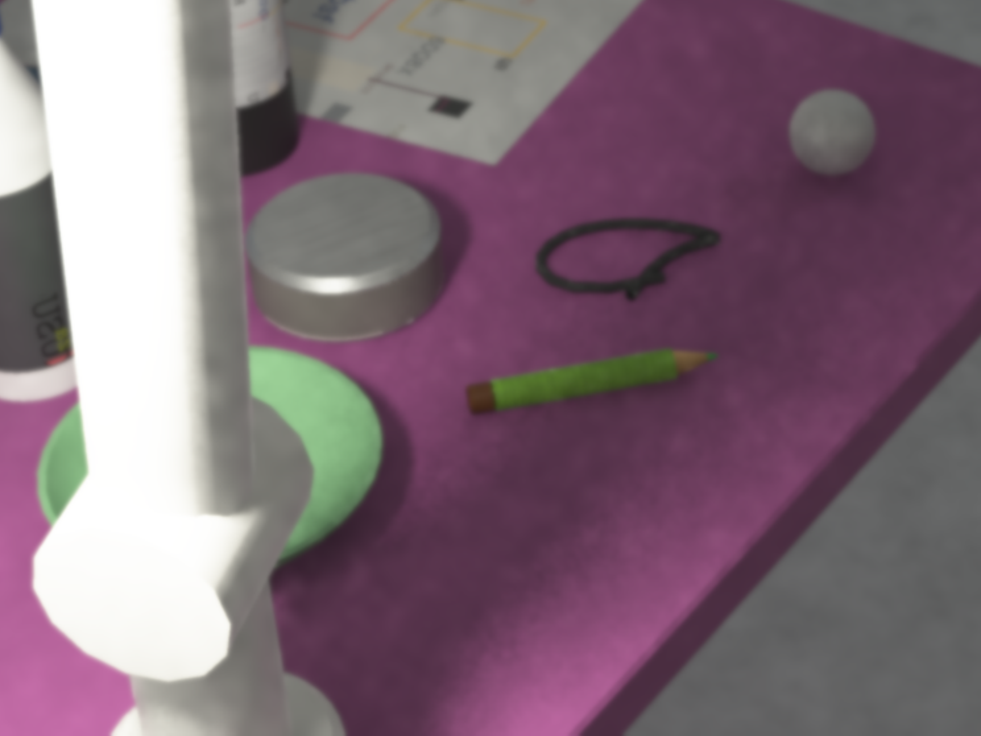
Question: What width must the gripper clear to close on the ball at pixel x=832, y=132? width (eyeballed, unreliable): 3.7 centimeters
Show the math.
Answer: Distance ~ 101.8 cm
Endpoints: (790, 132), (873, 132)
Size in the image = 873 - 790 = 83 px
Focal length ~ 2190 px
Actual size = distance * size in the image / focal length = 101.8 * 83 / 2190 = 3.9 cm
